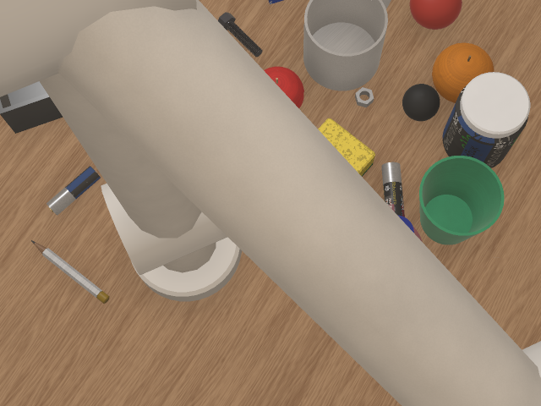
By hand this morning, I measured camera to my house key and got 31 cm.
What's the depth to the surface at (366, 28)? 102.8 cm
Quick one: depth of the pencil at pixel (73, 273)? 94.7 cm
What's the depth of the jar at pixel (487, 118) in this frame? 88.2 cm
